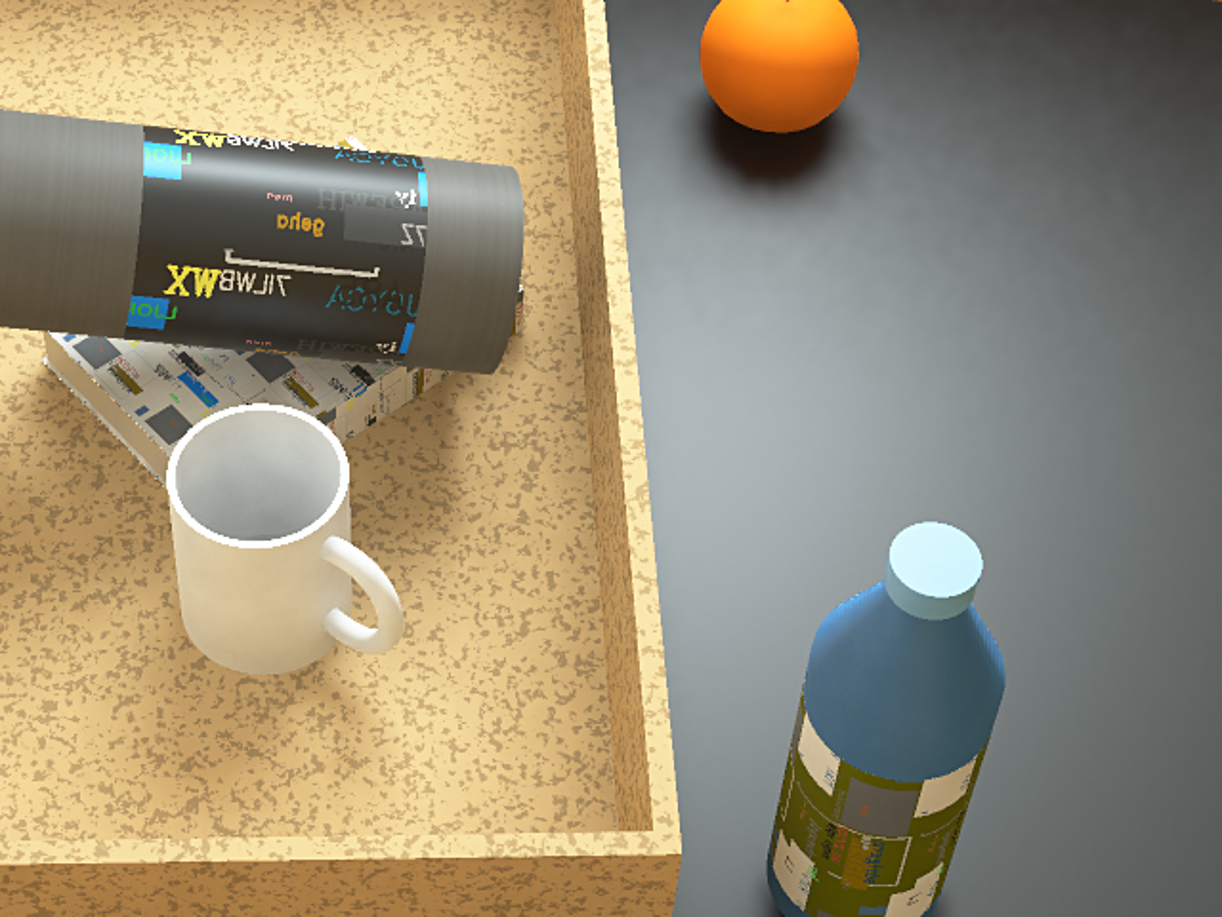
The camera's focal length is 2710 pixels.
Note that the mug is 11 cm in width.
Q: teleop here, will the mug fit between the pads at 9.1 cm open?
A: no
